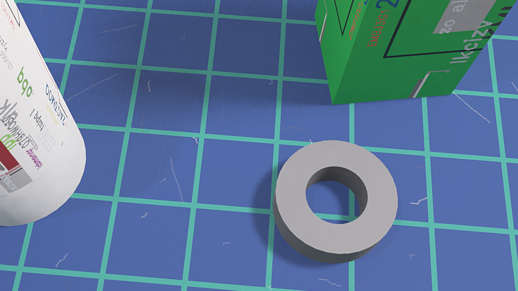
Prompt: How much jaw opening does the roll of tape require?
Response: Approximately 6.2 centimetres.

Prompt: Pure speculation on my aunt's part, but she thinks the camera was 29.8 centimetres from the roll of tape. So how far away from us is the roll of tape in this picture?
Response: 29.4 centimetres.

